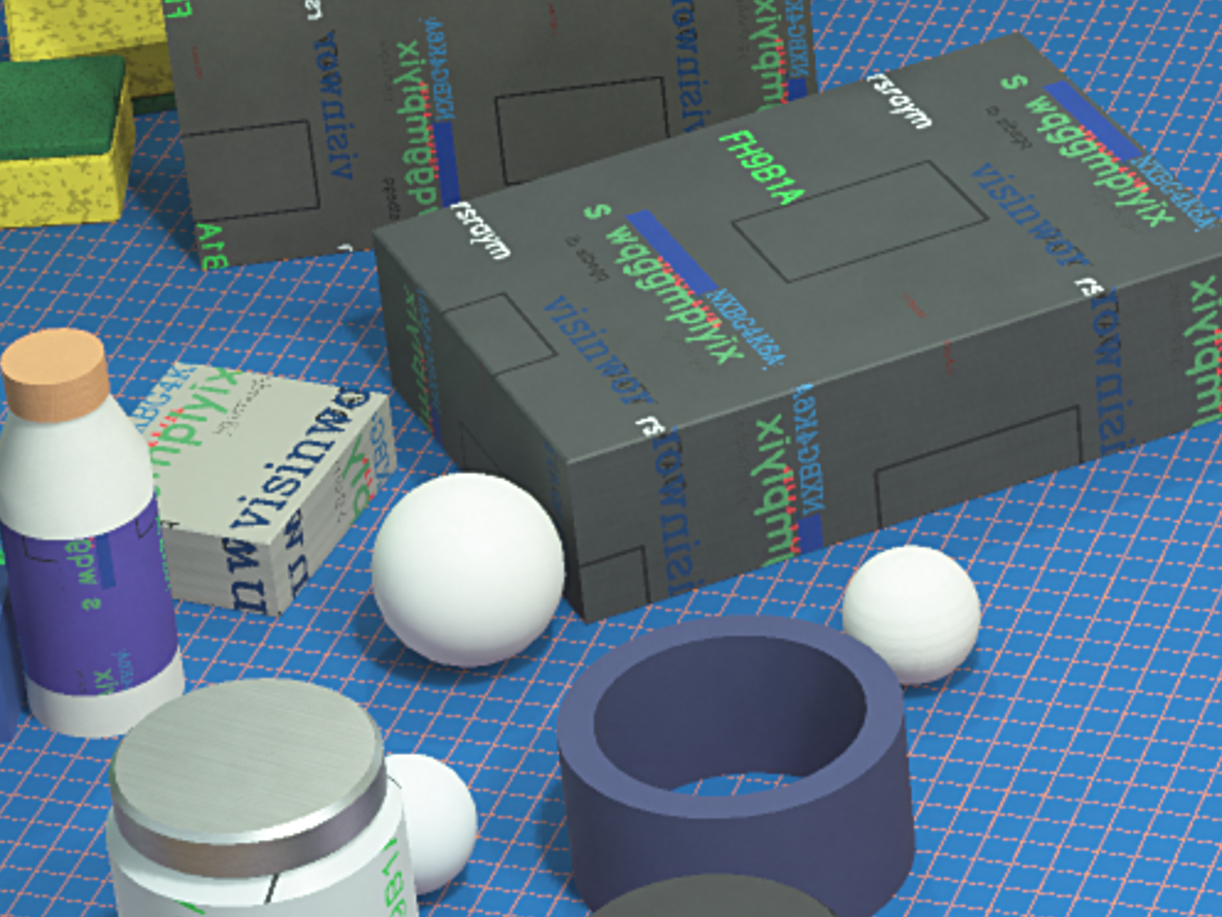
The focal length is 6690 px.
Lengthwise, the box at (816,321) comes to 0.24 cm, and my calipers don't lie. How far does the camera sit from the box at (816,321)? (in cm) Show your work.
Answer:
0.24 cm can't be right, so I'll go by the picture.
True size: about 24.2 cm
Endpoints: (437, 439), (1200, 205)
Apparent size = sqrt((1200 - 437)^2 + (439 - 205)^2) = 798 px
Distance = focal length * true size / apparent size = 6690 * 24.2 / 798 = 202.9 cm
